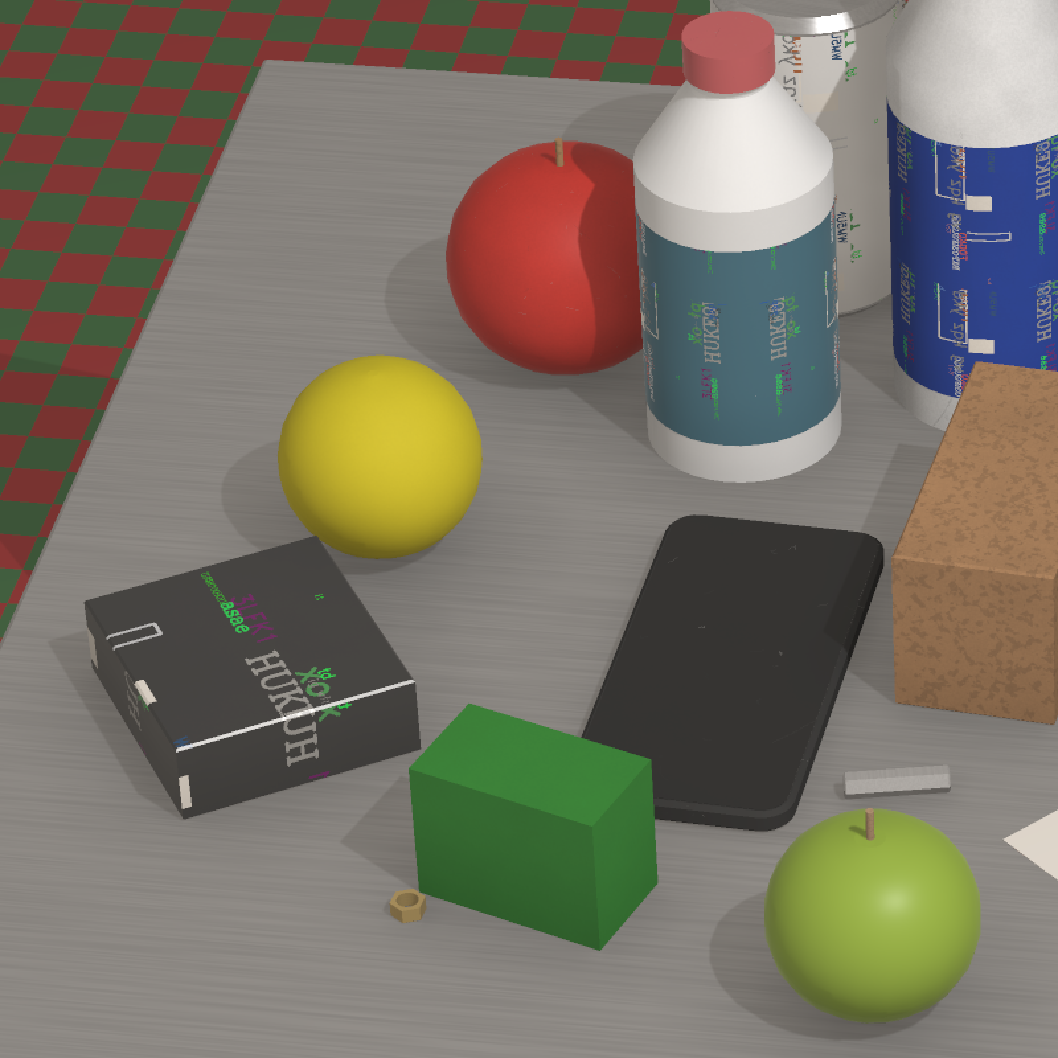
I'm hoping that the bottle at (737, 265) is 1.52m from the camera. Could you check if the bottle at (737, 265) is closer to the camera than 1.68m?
No

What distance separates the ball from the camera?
Approx. 1.96m

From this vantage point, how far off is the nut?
Approx. 1.86m

